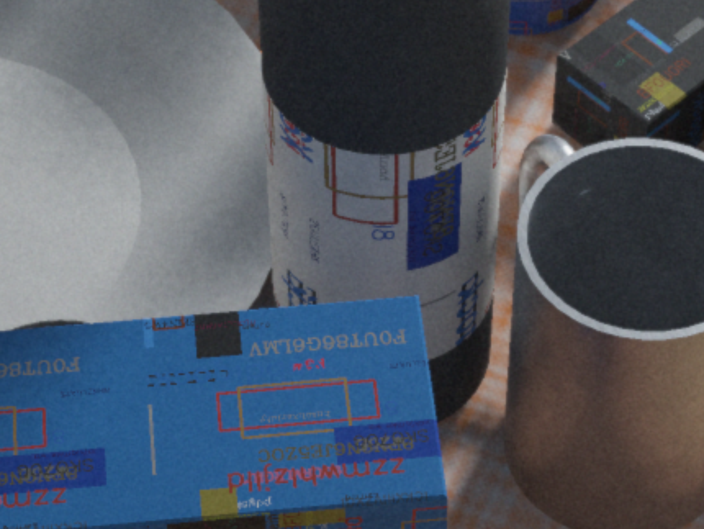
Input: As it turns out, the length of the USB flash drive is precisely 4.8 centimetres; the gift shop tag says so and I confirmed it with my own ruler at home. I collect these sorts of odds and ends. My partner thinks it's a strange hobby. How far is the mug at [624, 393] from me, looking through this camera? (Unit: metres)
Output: 0.815
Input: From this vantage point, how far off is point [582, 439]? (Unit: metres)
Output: 0.842
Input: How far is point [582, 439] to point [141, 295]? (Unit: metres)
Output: 0.182
